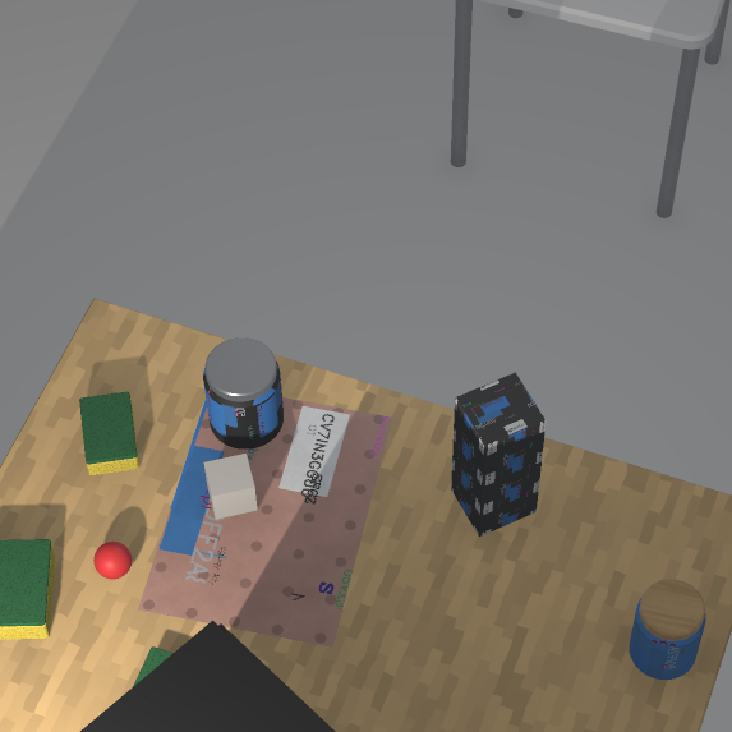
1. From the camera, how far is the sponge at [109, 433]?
8.1 feet
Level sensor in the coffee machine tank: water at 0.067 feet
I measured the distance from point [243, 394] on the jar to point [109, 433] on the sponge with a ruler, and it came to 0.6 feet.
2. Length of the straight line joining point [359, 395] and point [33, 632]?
1.6 feet
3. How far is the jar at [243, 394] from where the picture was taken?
7.9 feet
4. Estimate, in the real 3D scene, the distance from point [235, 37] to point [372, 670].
6.3 feet
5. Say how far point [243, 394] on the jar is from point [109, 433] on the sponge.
0.6 feet
